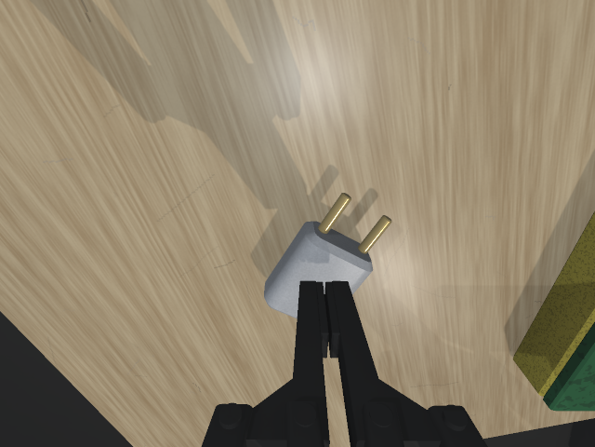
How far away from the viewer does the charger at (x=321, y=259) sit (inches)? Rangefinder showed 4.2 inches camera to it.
That's 4.2 inches.
